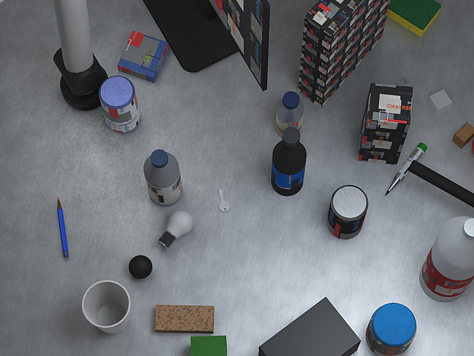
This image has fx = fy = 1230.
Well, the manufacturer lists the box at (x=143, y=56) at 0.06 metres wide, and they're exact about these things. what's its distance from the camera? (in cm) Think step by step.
True size: about 6.0 cm (from the question)
Edges: (125, 48), (161, 64)
Size in pixels = sqrt((161 - 125)^2 + (64 - 48)^2) = 39 px
Distance from the camera = focal length * true size / size in pixels = 1230 * 6.0 / 39 = 189.2 cm
